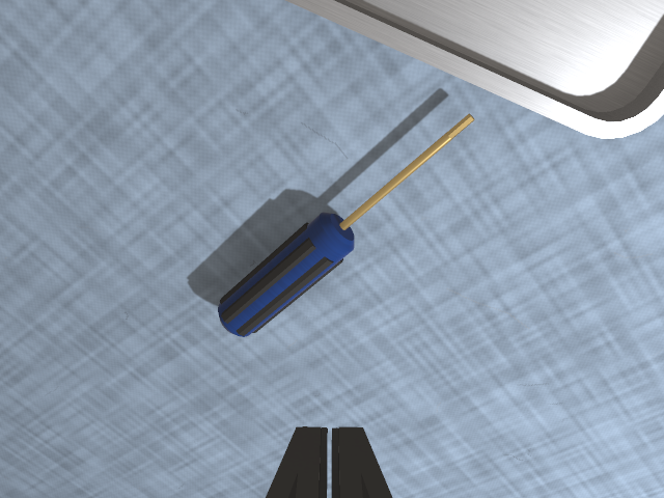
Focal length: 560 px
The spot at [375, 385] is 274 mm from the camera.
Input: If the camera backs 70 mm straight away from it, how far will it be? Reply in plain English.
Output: It works out to 344 mm.
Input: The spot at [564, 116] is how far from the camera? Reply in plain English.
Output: The depth of the spot at [564, 116] is 187 mm.
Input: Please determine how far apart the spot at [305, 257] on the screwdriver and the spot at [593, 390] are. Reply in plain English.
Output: As the crow flies, the spot at [305, 257] on the screwdriver to the spot at [593, 390] is 158 mm.
